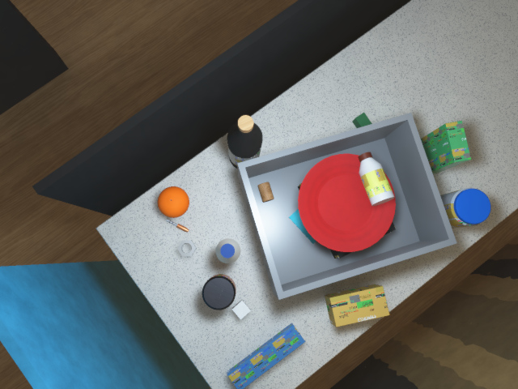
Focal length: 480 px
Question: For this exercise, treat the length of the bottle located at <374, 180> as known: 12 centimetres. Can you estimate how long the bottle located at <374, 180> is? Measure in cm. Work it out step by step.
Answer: Actual size = 12.0 cm (from the question)
So the length is 12.0 cm.
